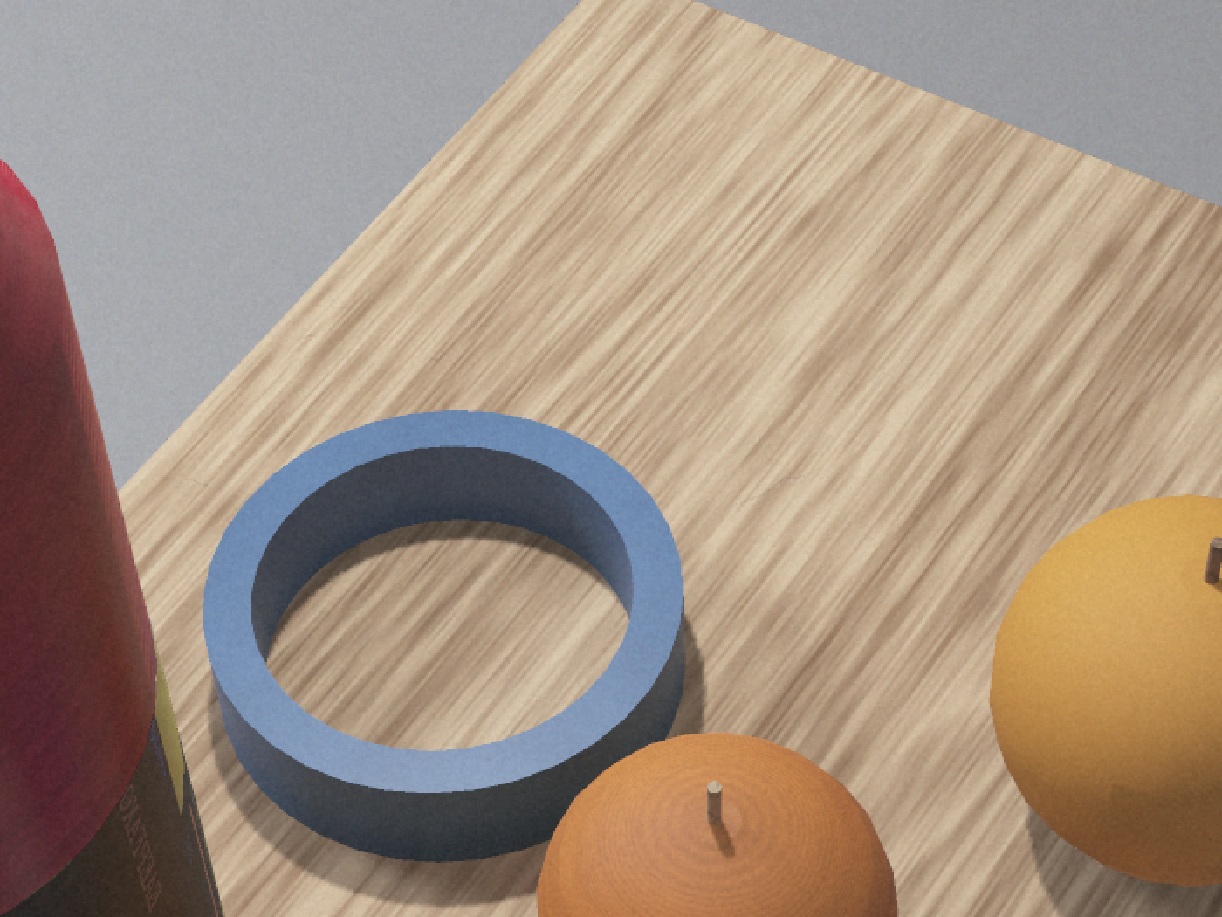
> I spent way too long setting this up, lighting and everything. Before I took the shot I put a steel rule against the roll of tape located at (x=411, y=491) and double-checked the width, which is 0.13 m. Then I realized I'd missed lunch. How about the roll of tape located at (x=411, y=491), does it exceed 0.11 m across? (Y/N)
Y.
